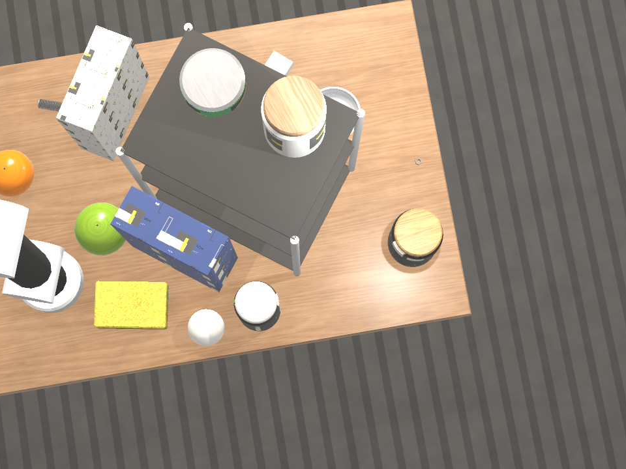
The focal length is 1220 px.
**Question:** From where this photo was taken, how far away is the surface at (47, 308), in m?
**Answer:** Maybe 1.89 metres.

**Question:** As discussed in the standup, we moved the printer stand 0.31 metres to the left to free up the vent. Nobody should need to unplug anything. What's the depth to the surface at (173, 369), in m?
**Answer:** 2.55 metres, roughly.

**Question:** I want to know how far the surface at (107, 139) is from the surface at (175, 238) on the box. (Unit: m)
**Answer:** I get 0.24 metres.

